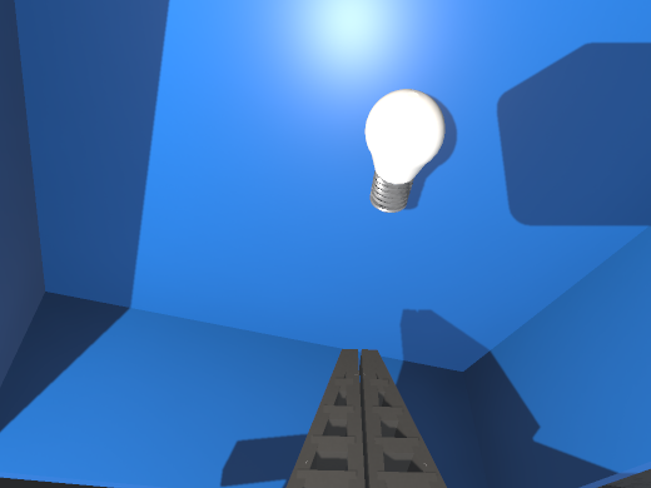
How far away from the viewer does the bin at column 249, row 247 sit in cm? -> The camera sees the bin at column 249, row 247 at a depth of 17.9 centimetres.
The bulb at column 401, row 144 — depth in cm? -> The depth of the bulb at column 401, row 144 is 12.1 centimetres.
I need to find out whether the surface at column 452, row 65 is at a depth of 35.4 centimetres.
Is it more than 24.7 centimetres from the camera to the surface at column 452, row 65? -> Nope
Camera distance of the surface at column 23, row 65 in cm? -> The surface at column 23, row 65 has a depth from the camera of 12.6 centimetres.
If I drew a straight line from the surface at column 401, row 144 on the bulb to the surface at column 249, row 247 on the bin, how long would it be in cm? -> The straight-line distance between the surface at column 401, row 144 on the bulb and the surface at column 249, row 247 on the bin is 8 centimetres.
